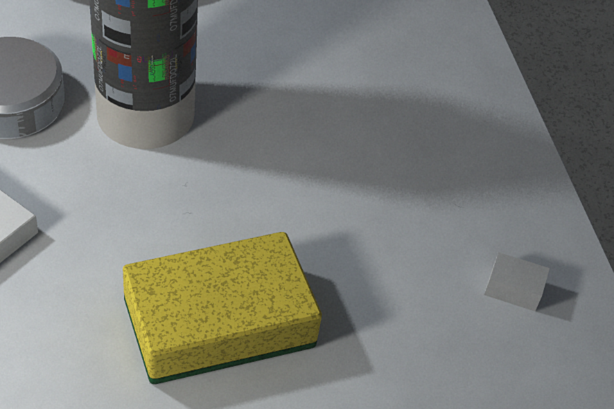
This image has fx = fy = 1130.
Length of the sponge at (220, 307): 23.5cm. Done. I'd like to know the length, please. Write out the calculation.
True span ≈ 23.5 cm (from the question)
So the length is 23.5 cm.
